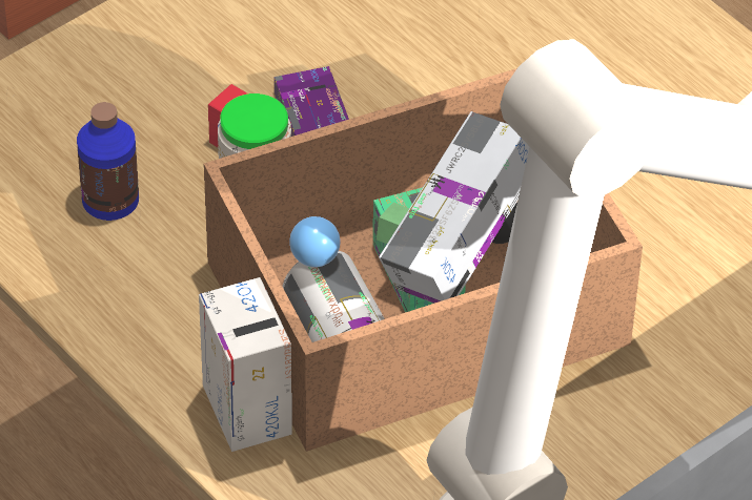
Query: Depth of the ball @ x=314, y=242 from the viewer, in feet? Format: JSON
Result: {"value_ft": 11.6}
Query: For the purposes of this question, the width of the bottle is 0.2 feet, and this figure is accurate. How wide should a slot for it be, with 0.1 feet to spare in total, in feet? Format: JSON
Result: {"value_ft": 0.3}
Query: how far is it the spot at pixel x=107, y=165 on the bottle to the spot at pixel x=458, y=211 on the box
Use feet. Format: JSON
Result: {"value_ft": 1.3}
